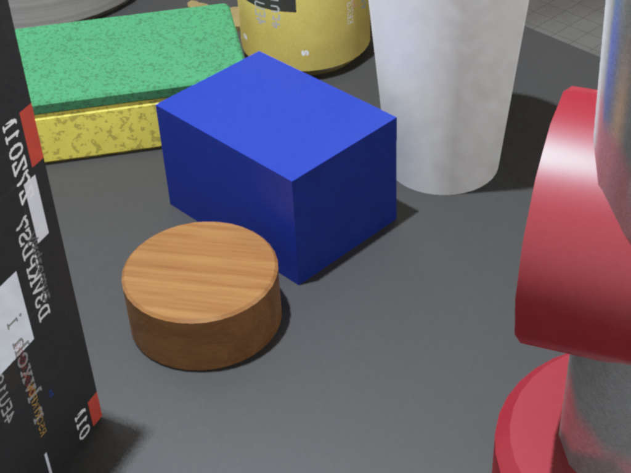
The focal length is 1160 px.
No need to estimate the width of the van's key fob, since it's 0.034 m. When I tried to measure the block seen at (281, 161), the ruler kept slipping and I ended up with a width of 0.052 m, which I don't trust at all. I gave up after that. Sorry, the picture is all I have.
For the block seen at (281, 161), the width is 0.066 m.
